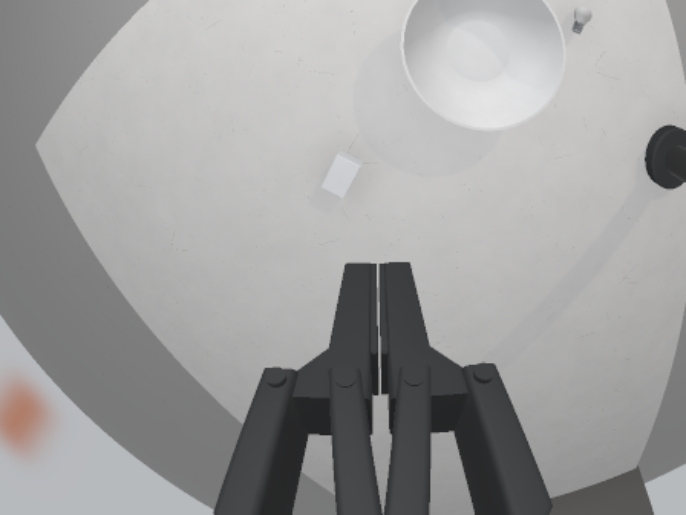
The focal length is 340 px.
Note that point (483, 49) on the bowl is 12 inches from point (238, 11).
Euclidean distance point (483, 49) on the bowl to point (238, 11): 12 inches
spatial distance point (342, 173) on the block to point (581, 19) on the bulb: 14 inches
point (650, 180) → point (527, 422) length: 23 inches
